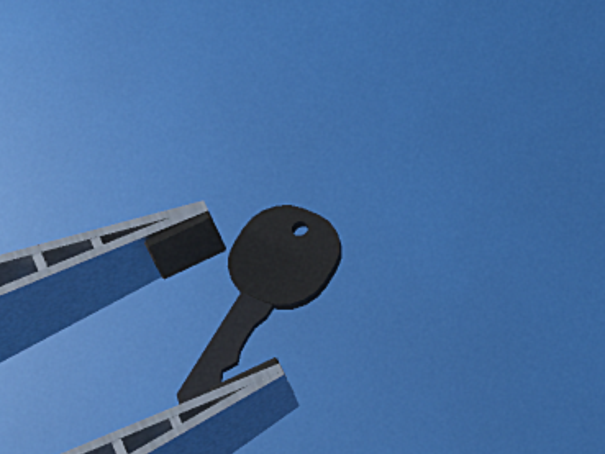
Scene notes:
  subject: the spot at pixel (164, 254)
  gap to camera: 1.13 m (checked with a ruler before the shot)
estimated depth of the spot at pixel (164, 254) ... 1.13 m
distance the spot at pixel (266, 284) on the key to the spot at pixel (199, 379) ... 0.04 m
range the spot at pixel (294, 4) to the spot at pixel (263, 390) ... 0.53 m
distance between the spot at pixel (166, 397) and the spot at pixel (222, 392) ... 0.47 m
